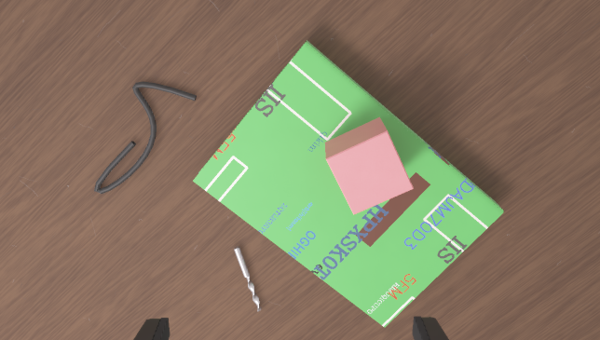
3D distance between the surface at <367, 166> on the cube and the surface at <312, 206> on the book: 70 millimetres
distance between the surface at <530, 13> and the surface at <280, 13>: 172 millimetres
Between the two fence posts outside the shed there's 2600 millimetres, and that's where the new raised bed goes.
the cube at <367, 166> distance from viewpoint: 320 millimetres
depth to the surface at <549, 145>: 374 millimetres
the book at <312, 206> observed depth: 375 millimetres
